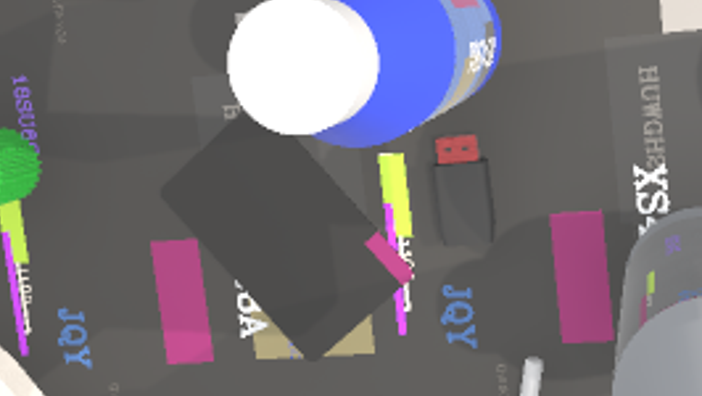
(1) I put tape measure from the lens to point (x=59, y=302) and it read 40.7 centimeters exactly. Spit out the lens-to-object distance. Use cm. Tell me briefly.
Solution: The range from the camera to point (x=59, y=302) is 40.7 centimeters.
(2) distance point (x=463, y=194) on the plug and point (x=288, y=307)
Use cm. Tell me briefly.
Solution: Point (x=463, y=194) on the plug and point (x=288, y=307) are 8.2 centimeters apart.
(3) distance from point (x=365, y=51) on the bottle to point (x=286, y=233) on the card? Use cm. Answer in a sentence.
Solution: A string stretched from point (x=365, y=51) on the bottle to point (x=286, y=233) on the card would measure 16.6 centimeters.
